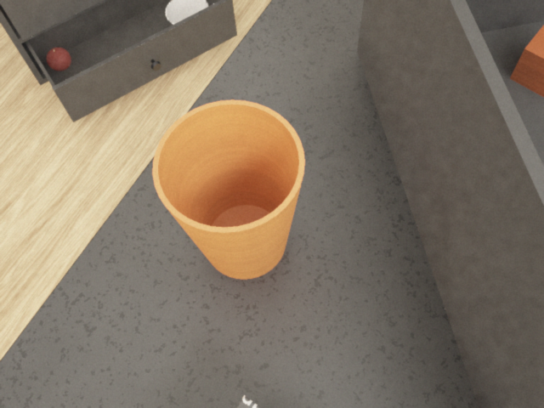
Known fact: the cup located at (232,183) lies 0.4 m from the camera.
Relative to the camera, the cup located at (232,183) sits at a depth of 0.4 m.
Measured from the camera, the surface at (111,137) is 1.56 m away.
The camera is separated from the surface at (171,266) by 0.41 m.
